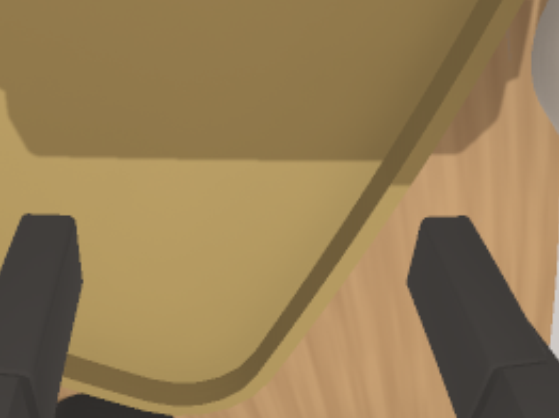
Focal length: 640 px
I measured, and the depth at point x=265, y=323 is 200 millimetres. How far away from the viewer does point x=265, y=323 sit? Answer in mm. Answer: 200 millimetres from the camera.
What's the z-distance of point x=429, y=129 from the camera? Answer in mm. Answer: 154 millimetres from the camera.
